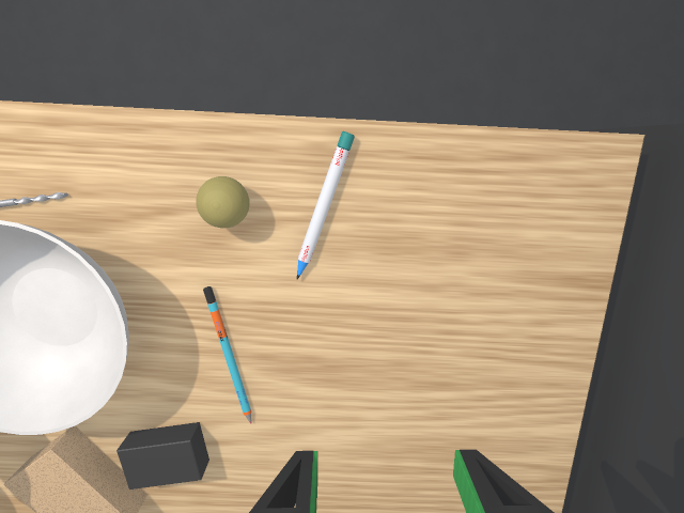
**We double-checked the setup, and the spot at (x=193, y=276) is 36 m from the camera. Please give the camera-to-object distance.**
I think there's been a mix-up: it looks like 35.9 centimetres, not 36 m.

